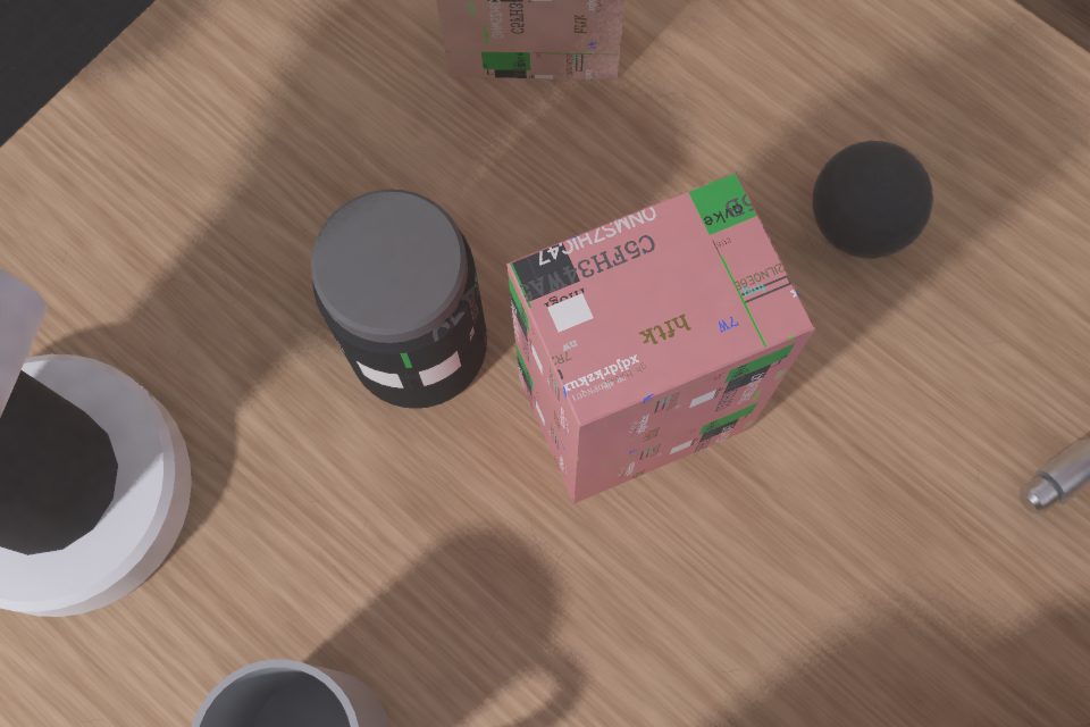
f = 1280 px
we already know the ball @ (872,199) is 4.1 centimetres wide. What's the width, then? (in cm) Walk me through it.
Actual span ~ 4.1 cm (as stated)
Answer: 4.1 cm
